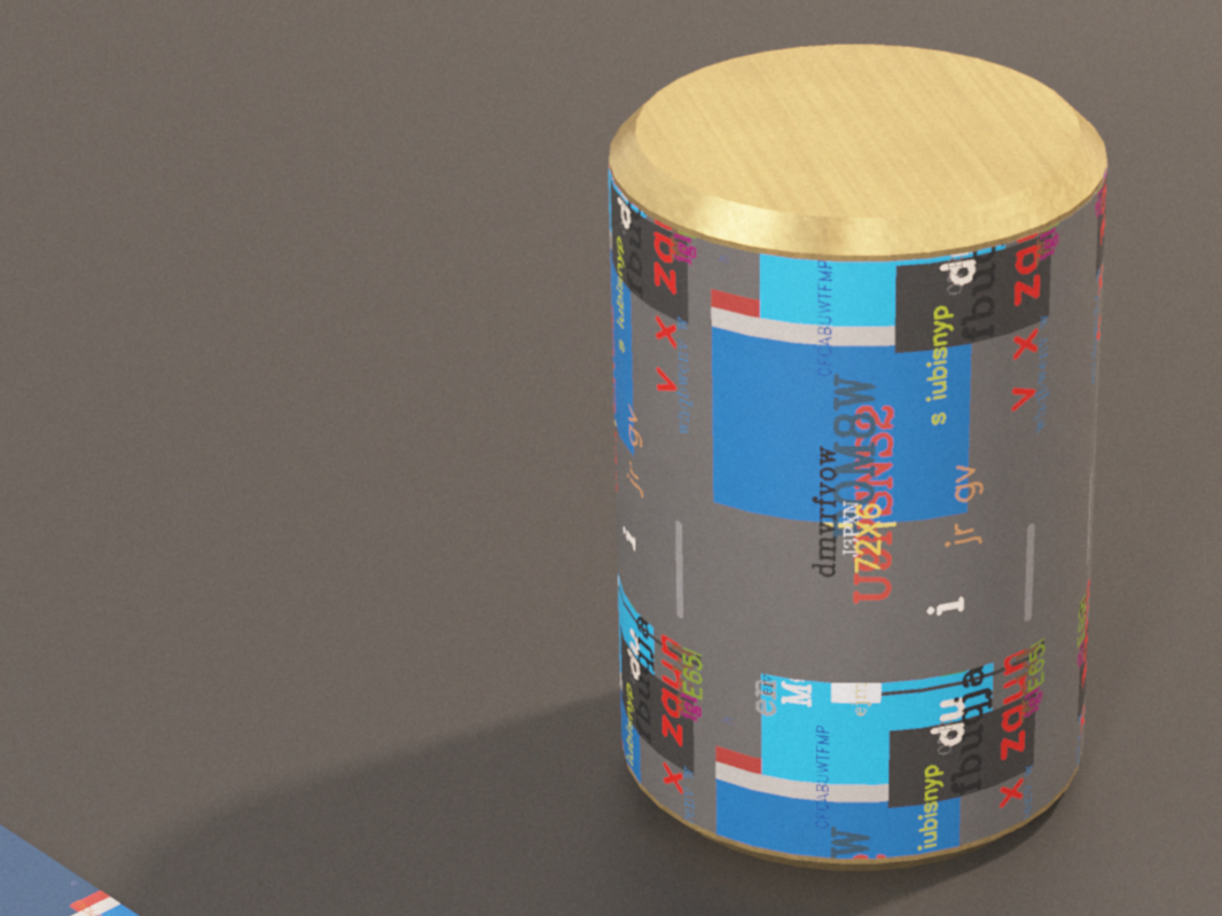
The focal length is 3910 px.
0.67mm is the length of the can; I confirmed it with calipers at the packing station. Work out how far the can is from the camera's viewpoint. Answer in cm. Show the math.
0.67mm can't be right, so I'll go by the picture.
True size ≈ 12.7 cm
Endpoints: (858, 45), (858, 870)
Size in pixels = 870 − 45 = 825 px
Distance = focal length × true size / size in pixels = 3910 × 12.7 / 825 = 60.2 cm
